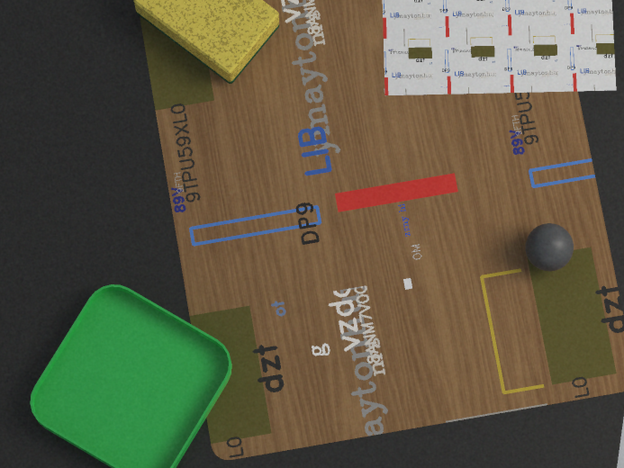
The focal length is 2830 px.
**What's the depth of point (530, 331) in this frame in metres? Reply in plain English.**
Maybe 2.52 meters.

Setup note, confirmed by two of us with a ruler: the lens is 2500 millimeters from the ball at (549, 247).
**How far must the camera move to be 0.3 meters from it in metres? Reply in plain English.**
It works out to 2.2 meters.

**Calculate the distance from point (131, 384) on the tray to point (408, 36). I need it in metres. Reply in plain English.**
I get 0.41 meters.

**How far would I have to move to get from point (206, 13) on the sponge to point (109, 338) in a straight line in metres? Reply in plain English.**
Straight line: 0.31 meters.

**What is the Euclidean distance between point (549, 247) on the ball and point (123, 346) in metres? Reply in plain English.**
I get 0.39 meters.

